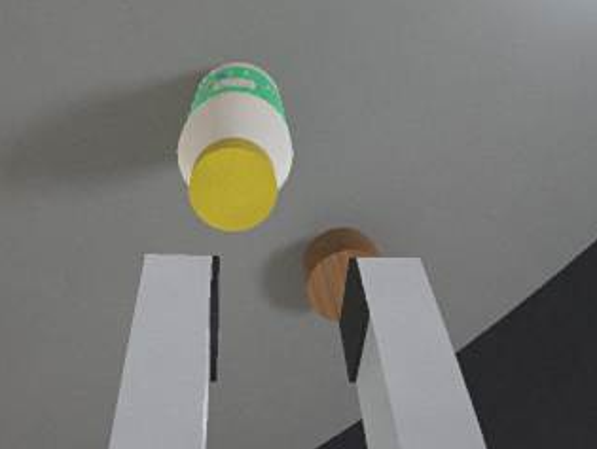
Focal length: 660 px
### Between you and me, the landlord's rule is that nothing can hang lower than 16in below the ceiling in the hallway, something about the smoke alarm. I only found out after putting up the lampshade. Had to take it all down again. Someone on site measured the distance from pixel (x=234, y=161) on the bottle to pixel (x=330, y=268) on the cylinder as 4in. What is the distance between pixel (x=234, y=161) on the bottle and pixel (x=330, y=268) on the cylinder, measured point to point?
4in.

